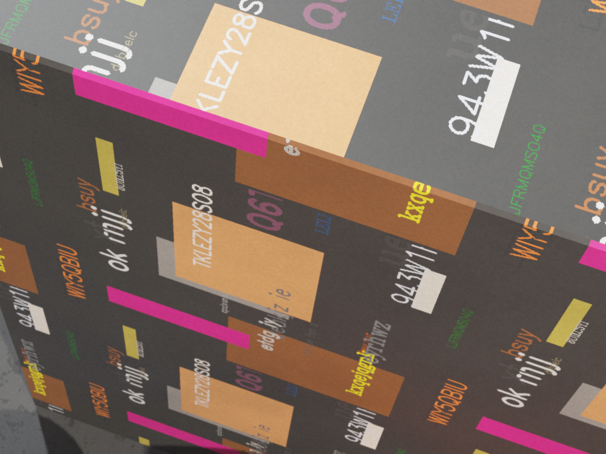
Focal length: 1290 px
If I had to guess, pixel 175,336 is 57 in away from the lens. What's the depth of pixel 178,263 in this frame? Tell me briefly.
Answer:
Somewhere near 10.4 in.
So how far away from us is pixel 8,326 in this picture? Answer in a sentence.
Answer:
It's 13.3 in away.
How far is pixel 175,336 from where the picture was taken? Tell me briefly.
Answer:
Estimated at 11.9 in.
